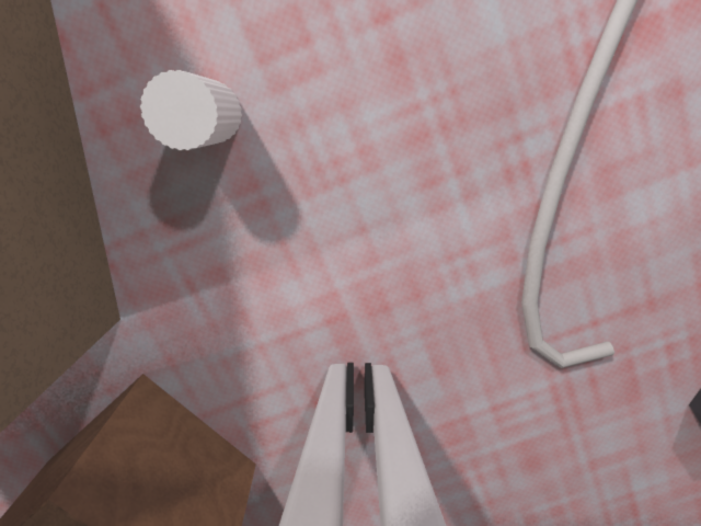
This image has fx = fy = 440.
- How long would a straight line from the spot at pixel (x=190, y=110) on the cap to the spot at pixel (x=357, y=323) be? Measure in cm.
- about 8 centimeters
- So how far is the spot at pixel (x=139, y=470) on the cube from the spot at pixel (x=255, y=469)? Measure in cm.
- about 4.9 centimeters
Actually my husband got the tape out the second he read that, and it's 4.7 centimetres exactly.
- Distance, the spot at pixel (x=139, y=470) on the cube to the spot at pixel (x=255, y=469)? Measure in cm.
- 4.7 centimeters
